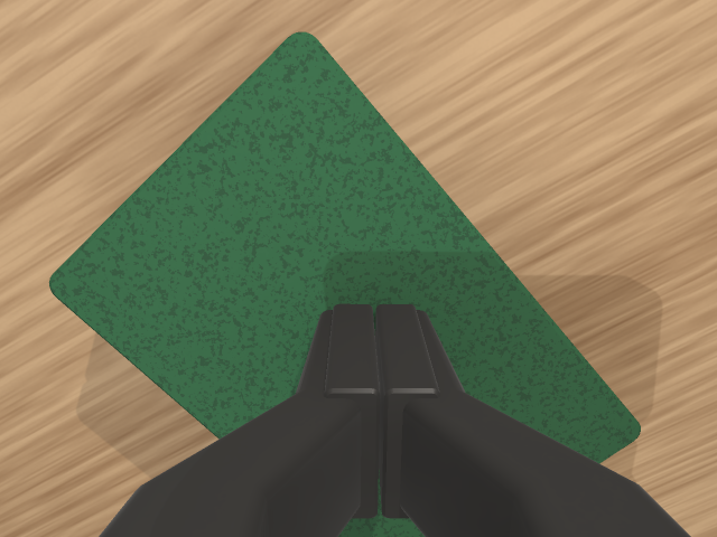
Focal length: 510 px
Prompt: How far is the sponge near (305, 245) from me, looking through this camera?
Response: 3.9 inches.

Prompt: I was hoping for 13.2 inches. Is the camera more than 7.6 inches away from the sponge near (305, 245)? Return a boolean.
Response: False

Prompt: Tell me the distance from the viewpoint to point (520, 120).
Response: Roughly 4.9 inches.

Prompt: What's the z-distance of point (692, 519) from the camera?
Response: Around 6.3 inches.

